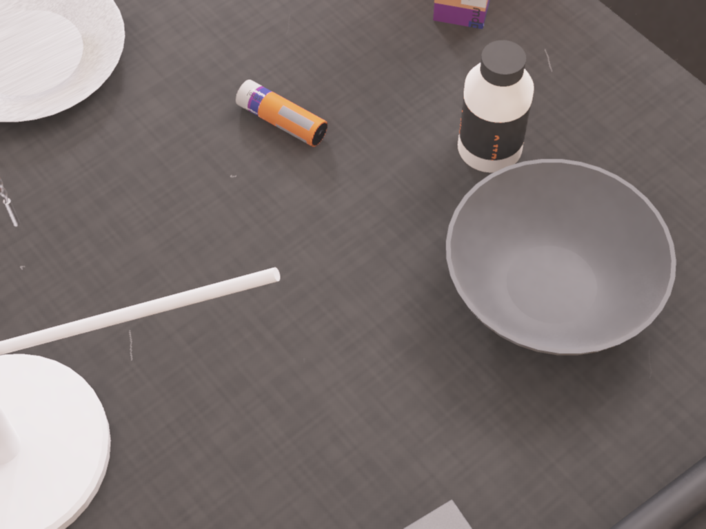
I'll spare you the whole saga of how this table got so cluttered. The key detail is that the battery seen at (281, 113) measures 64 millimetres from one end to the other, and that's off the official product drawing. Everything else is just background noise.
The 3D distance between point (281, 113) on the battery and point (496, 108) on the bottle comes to 143 millimetres.
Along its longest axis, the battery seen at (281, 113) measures 64 millimetres.
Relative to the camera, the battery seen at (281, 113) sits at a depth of 778 millimetres.
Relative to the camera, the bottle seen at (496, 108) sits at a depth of 721 millimetres.
